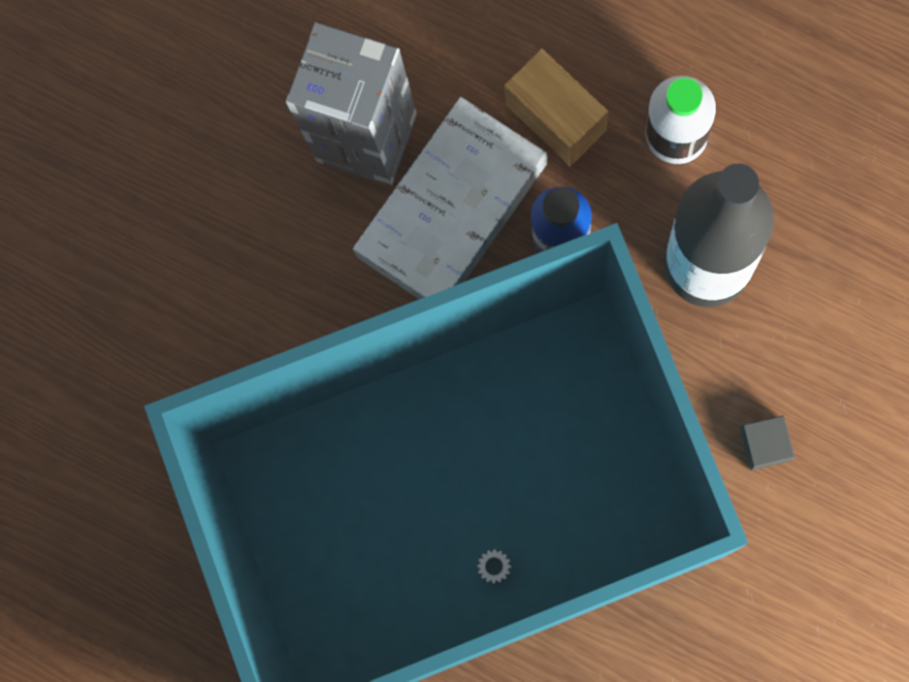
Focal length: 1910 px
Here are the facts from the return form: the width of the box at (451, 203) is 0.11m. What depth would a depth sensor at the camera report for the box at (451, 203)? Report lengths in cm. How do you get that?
Physical size ≈ 11.0 cm, as given
Opposite edges: (407, 174), (496, 236)
Apparent size = √((496 − 407)² + (236 − 174)²) = 108 px
Distance from the camera = focal length × physical size ÷ apparent size = 1910 × 11.0 ÷ 108 = 194.5 cm
